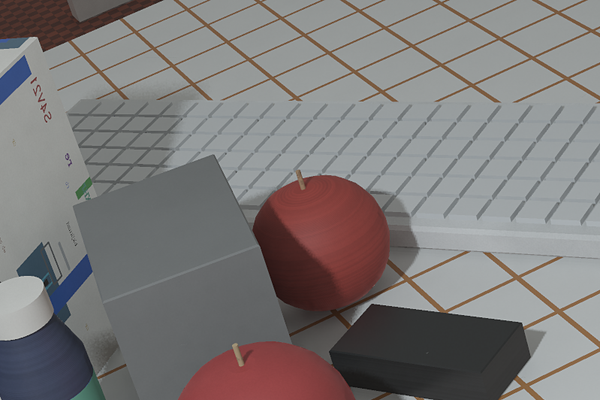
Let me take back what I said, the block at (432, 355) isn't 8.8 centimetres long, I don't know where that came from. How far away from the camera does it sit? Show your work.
Actual size ≈ 8.8 cm
Edge pixels: (336, 344), (522, 367)
Size in pixels = √((522 − 336)² + (367 − 344)²) = 187 px
Focal length ≈ 1890 px
Distance from the camera = focal length × actual size ÷ size in pixels = 1890 × 8.8 ÷ 187 = 88.9 cm
